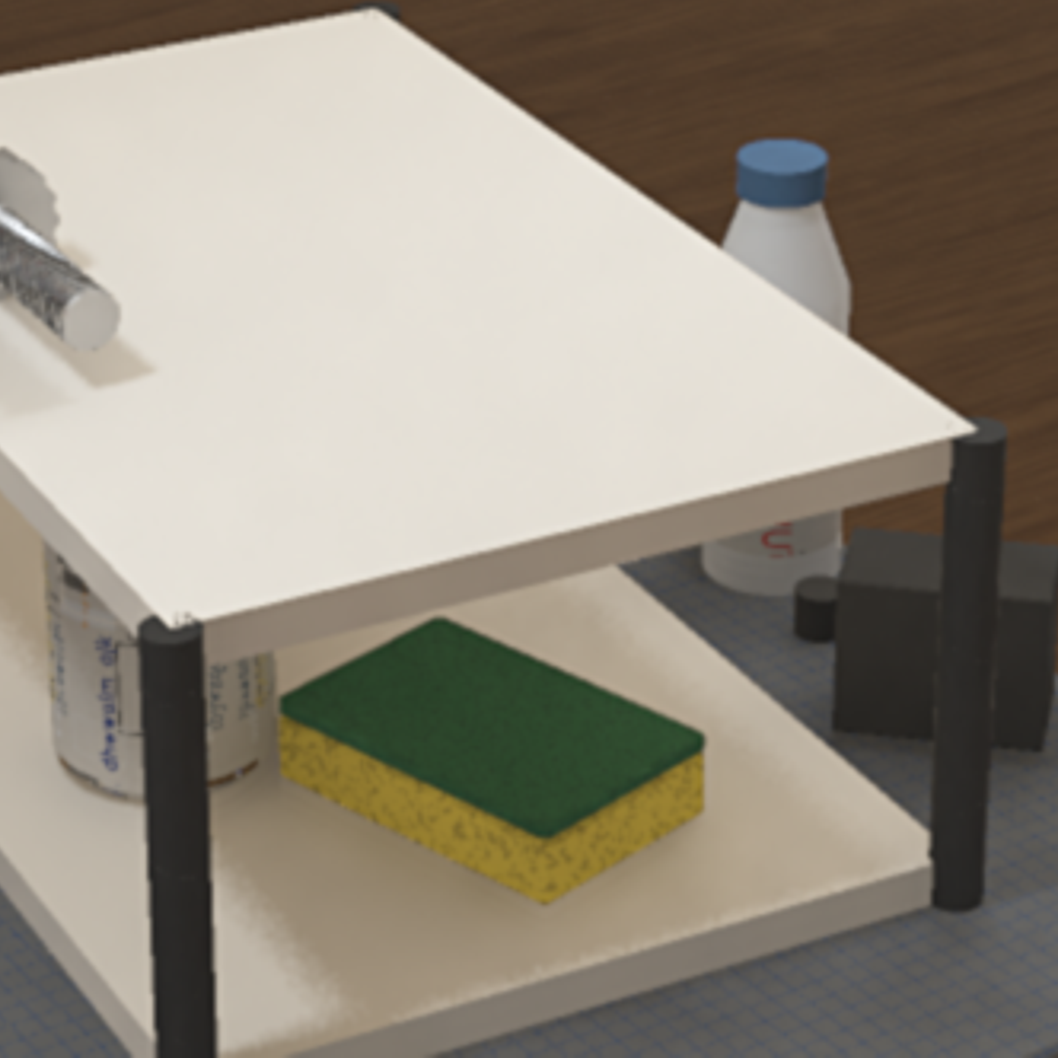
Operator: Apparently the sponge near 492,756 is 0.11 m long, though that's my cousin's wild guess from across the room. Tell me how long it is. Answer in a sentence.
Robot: The span of the sponge near 492,756 along its longest direction is 0.12 m.
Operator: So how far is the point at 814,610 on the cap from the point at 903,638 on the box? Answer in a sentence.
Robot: A string stretched from the point at 814,610 on the cap to the point at 903,638 on the box would measure 0.07 m.
